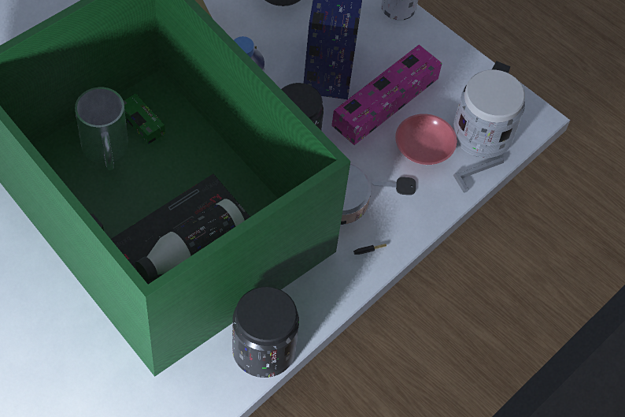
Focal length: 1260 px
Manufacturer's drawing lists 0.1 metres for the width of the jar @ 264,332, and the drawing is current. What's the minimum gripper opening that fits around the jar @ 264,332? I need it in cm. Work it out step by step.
True size = 10.0 cm (as stated)
Answer: 10.0 cm
